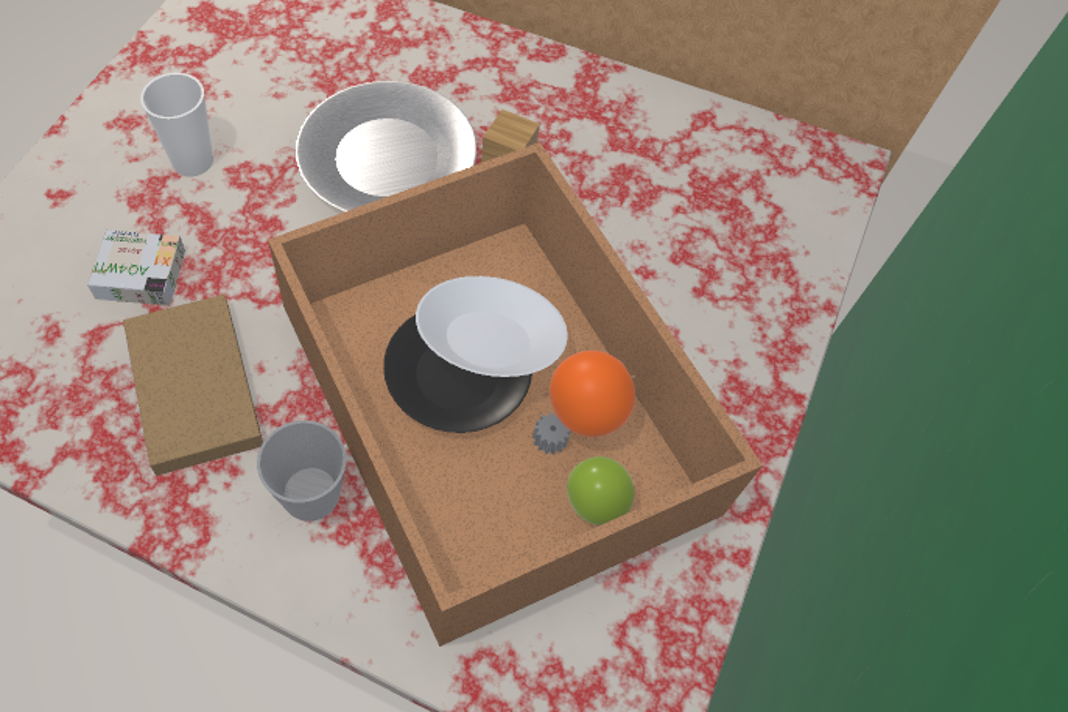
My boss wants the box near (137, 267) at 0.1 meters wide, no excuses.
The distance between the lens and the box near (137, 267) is 1.02 meters.
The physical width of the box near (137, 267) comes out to 0.09 meters.
